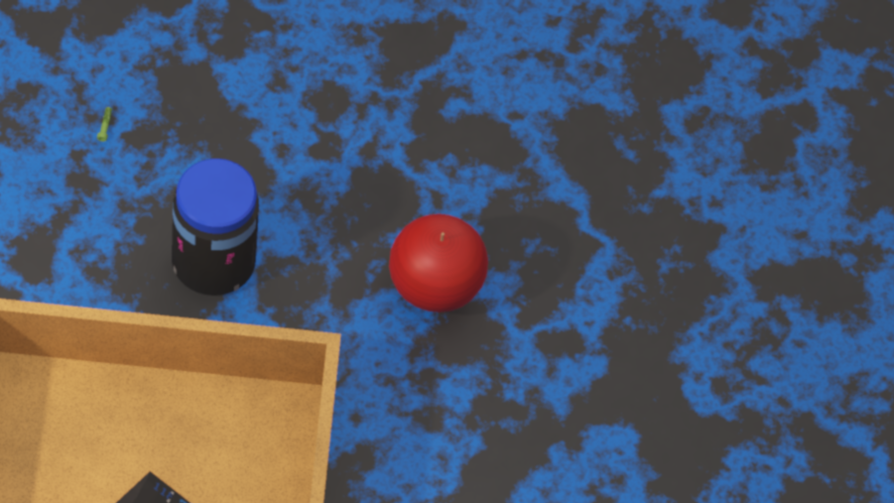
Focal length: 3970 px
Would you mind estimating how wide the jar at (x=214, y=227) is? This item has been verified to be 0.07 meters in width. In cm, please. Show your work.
True size = 7.0 cm, as given
So the width is 7.0 cm.
